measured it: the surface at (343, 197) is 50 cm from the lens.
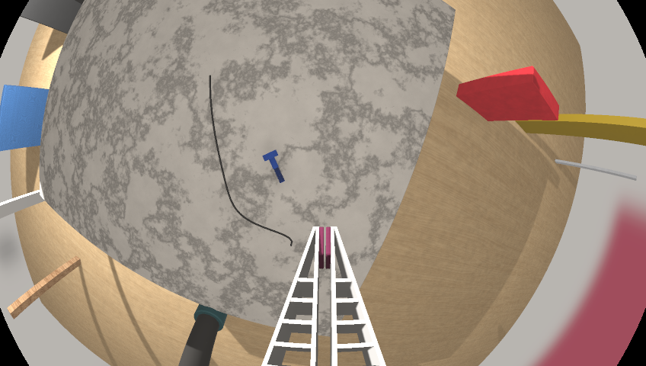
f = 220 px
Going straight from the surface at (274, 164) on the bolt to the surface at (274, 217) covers 12.8 cm.
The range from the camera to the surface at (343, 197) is 50 cm.
